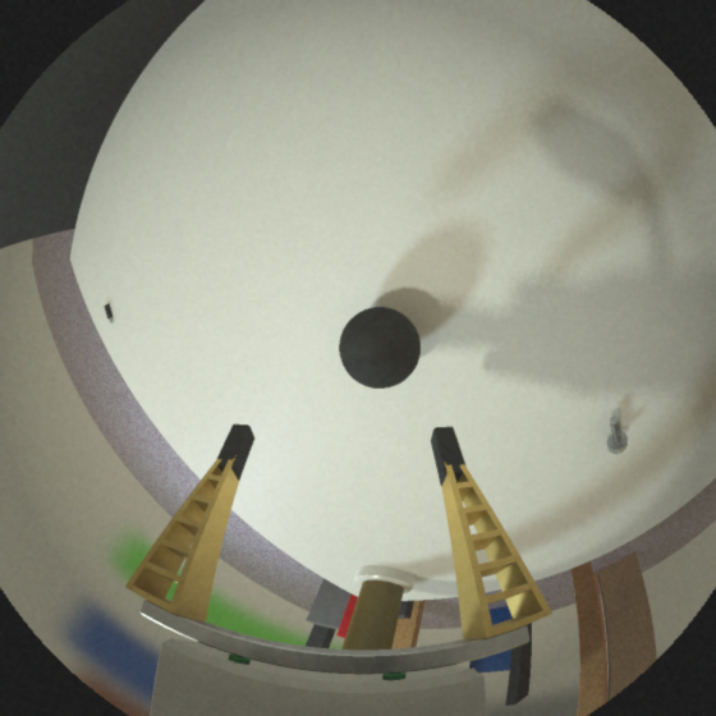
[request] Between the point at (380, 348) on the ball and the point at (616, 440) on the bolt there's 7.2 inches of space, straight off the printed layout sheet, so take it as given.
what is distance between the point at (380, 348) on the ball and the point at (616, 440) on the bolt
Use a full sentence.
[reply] The direct distance between the point at (380, 348) on the ball and the point at (616, 440) on the bolt works out to 7.2 inches.
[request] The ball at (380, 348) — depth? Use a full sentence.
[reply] The distance from the camera to the ball at (380, 348) is 4.3 inches.
